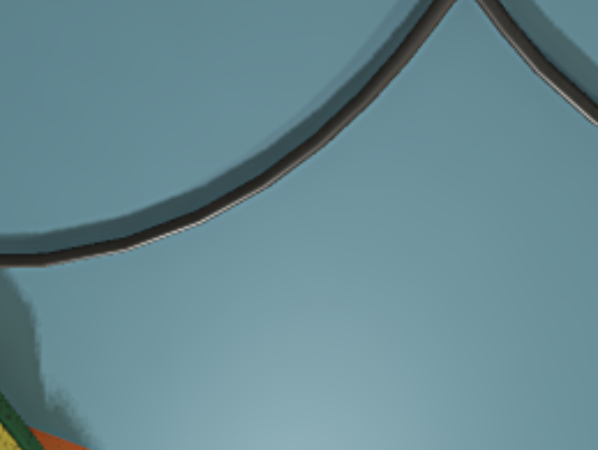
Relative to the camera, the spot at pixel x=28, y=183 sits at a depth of 25 centimetres.
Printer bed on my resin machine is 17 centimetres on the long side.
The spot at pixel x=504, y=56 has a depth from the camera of 20 centimetres.
